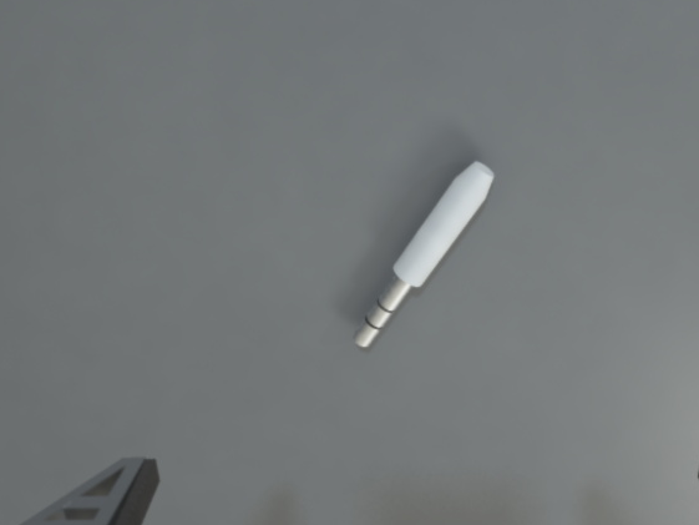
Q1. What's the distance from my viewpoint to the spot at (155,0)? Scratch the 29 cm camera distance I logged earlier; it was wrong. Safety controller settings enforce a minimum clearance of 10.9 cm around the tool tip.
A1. 19.9 cm

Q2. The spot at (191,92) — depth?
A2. 21 cm

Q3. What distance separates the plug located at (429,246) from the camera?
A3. 21.4 cm

